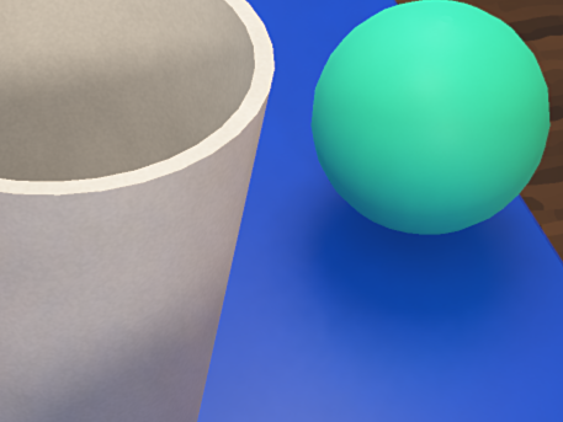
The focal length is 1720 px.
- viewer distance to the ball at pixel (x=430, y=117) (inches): 15
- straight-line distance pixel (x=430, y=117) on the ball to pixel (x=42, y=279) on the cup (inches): 5.7
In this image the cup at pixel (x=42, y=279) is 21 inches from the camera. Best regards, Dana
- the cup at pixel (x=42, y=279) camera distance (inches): 21
